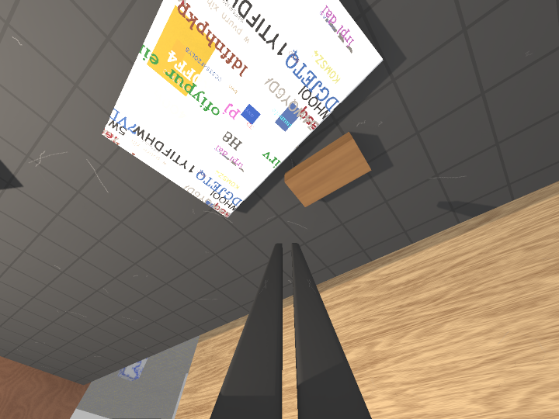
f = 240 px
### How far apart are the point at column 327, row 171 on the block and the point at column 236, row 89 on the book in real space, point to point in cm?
~9.4 cm.

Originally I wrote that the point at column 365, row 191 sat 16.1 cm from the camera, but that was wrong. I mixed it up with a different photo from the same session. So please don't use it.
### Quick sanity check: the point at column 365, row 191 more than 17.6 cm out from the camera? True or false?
True.

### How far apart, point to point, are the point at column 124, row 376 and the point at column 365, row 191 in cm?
~144.3 cm.

